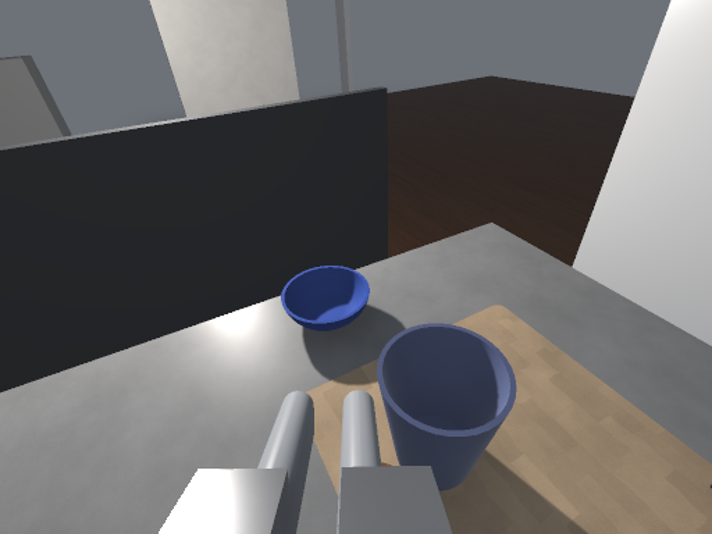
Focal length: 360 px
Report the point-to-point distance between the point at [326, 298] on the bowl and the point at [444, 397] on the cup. approximately 6.5 in
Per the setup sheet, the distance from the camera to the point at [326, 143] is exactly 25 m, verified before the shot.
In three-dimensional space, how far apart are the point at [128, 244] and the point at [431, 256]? approximately 18.8 in
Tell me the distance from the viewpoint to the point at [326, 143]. About 25 in, going by the photo. Is 25 m a typo?
